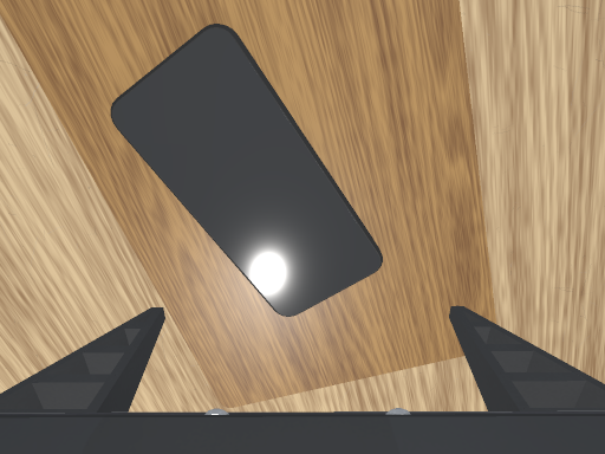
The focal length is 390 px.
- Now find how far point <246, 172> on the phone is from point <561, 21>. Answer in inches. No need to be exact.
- About 7 inches
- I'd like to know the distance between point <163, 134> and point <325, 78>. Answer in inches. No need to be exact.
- About 3 inches
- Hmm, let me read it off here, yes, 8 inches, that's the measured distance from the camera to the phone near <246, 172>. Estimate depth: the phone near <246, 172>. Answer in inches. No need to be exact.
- 8 inches
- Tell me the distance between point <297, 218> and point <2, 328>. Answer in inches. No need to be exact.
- About 8 inches
